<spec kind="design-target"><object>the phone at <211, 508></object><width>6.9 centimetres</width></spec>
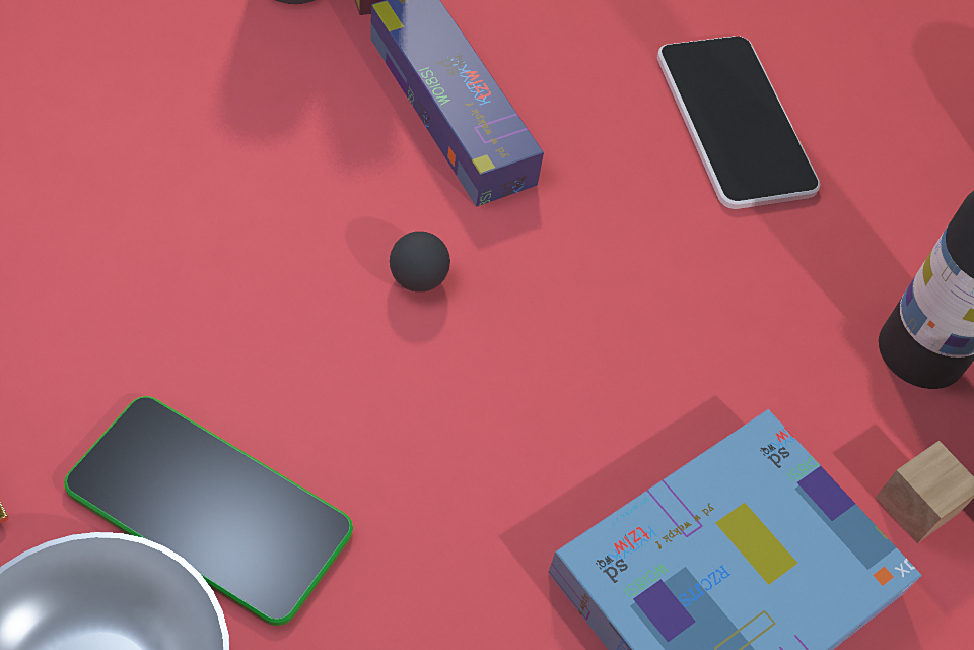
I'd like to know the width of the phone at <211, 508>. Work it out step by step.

Distance ≈ 74.1 cm
Endpoints: (178, 554), (242, 452)
Size in pixels = √((242 − 178)² + (554 − 452)²) = 120 px
Focal length ≈ 1280 px
Real size = distance × size in pixels ÷ focal length = 74.1 × 120 ÷ 1280 = 6.9 cm
